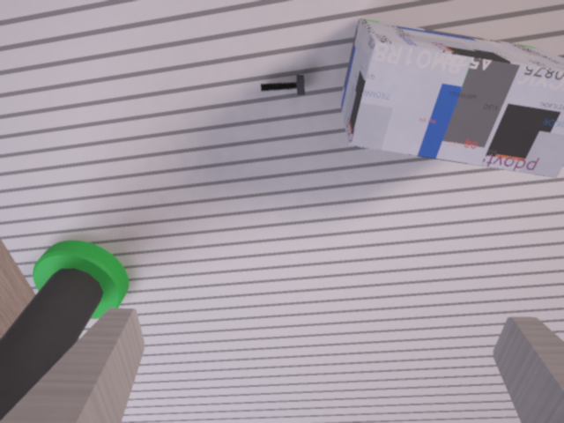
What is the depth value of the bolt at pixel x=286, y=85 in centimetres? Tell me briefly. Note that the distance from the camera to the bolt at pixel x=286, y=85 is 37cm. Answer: 37cm.
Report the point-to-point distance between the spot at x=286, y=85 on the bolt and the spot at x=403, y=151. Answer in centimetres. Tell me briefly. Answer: Straight line: 13.2cm.
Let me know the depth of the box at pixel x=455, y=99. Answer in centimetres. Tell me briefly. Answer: Depth: 27.3cm.
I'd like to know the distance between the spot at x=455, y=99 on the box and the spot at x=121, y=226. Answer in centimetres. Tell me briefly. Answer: It comes to 37.6cm.
